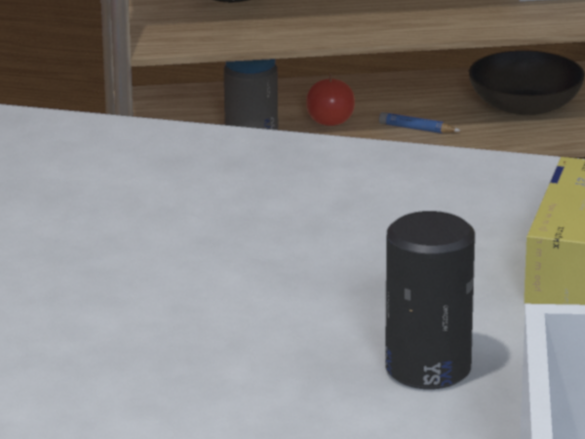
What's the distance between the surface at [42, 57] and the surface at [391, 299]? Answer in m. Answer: Straight line: 2.26 m.
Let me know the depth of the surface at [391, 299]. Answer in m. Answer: About 1.94 m from the camera.
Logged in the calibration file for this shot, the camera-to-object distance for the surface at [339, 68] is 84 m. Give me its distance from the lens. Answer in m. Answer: I think there's been a mix-up: it looks like 4.08 m, not 84 m.
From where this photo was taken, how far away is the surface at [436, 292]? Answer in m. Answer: Its depth is about 1.91 m.
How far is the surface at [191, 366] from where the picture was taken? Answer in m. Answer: That's 1.99 m.
